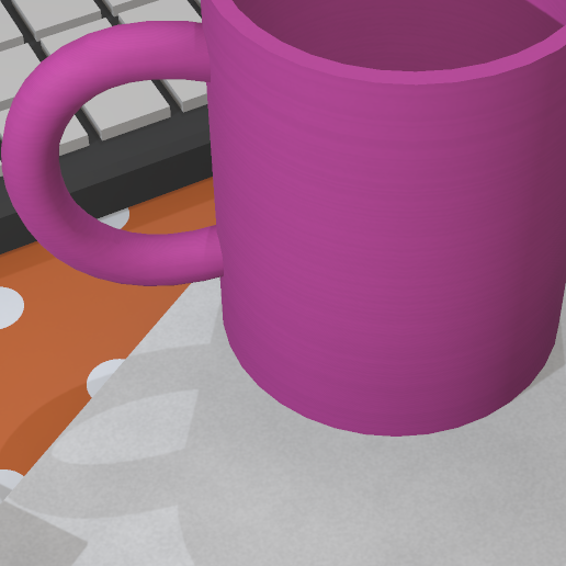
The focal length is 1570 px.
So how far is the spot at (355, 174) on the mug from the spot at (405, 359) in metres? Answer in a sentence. Taking depth into account, the spot at (355, 174) on the mug and the spot at (405, 359) are 0.045 meters apart.
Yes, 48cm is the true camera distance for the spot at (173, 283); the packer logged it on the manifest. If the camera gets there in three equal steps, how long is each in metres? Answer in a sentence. That would be 0.16 meters.
